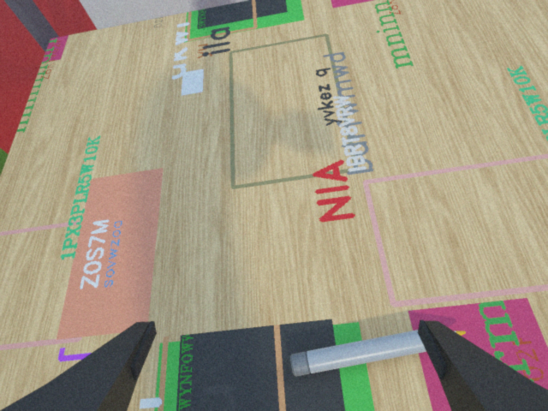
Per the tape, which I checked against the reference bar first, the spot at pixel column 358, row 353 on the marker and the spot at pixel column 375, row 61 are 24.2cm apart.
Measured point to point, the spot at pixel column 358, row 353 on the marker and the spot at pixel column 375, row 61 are 24.2cm apart.
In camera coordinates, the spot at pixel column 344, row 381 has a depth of 20.9cm.
